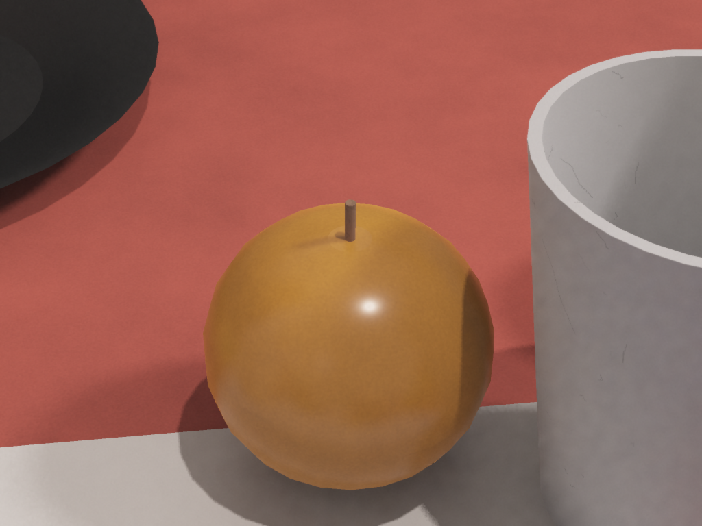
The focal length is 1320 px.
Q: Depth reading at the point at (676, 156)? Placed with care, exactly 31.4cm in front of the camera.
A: 31.4cm
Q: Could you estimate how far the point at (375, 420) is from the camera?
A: 29.5cm
